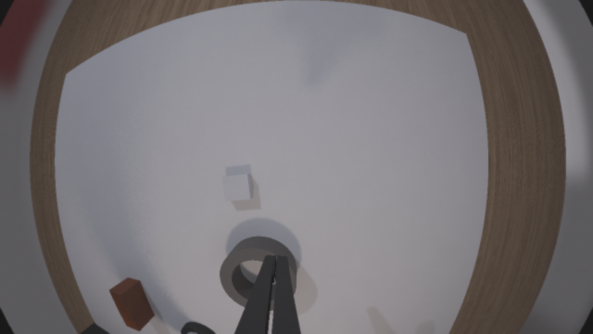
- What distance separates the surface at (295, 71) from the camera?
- 29.7 cm
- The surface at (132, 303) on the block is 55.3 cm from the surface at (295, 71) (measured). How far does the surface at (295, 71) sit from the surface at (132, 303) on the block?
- 55.3 cm
